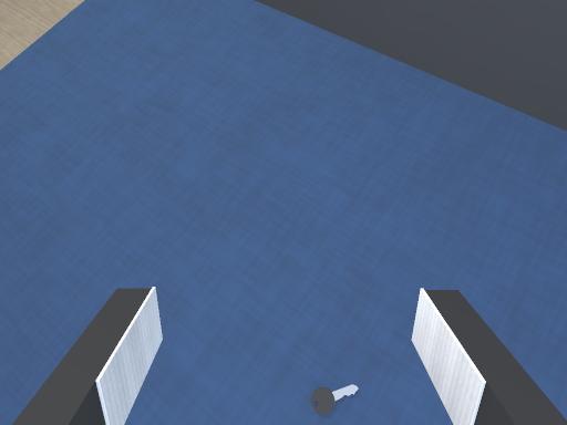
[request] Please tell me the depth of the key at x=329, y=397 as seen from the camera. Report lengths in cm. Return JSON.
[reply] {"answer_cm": 29.6}
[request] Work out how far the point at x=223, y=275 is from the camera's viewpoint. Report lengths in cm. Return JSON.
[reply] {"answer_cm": 35}
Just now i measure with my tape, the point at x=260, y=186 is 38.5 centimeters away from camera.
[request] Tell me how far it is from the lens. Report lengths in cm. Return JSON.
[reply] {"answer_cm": 38.5}
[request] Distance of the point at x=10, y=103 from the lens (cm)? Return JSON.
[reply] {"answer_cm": 47}
